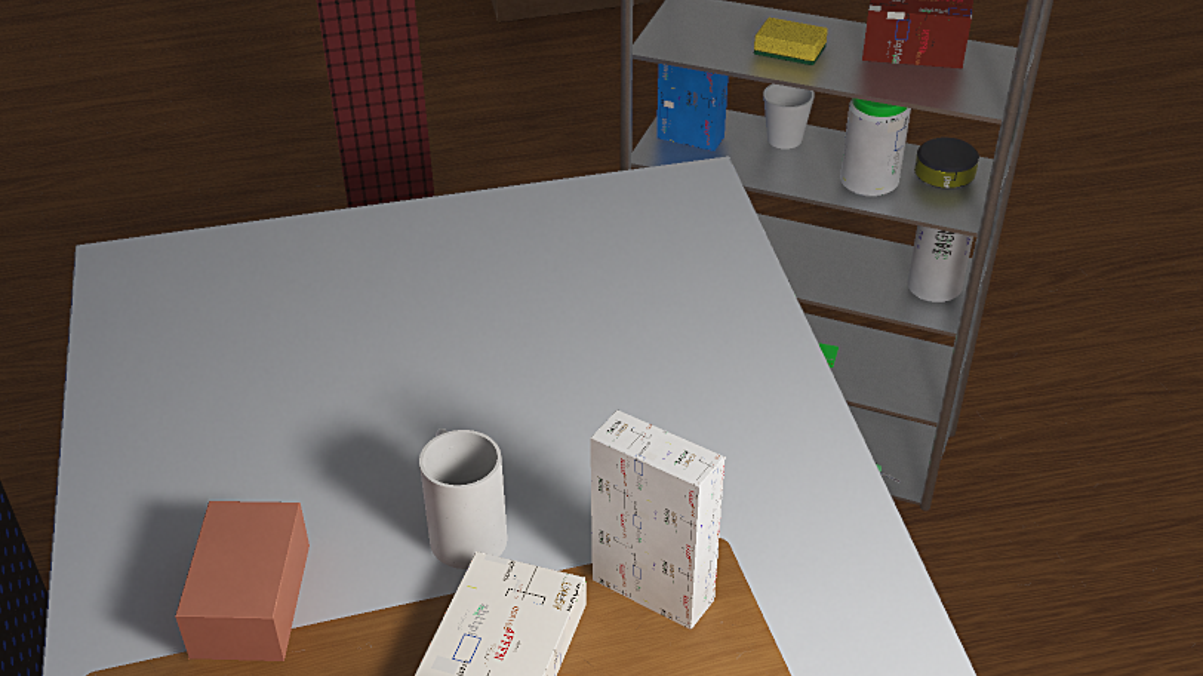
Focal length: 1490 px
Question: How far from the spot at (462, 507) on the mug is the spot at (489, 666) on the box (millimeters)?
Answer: 144

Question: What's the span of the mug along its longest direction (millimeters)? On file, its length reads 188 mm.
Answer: 188

